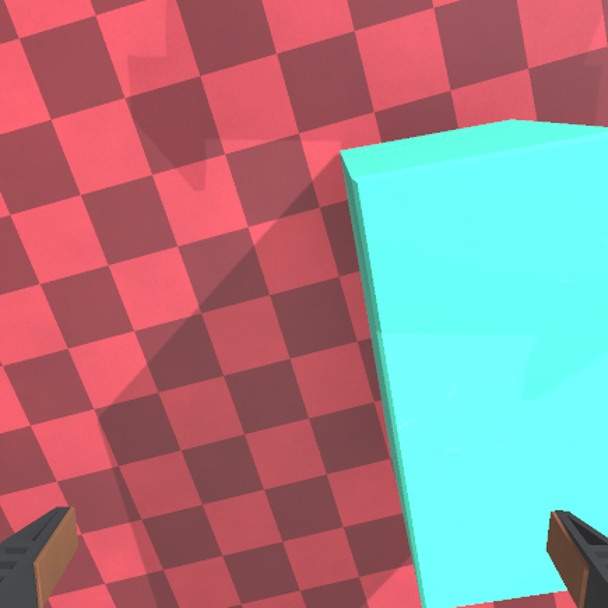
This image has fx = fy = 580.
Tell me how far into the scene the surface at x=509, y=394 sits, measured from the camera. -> About 14.8 centimetres.
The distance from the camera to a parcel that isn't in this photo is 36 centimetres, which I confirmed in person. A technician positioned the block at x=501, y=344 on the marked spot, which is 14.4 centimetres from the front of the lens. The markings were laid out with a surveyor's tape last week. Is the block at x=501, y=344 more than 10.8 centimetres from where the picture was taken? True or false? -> True.
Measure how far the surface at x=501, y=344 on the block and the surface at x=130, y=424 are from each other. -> About 16.6 centimetres.
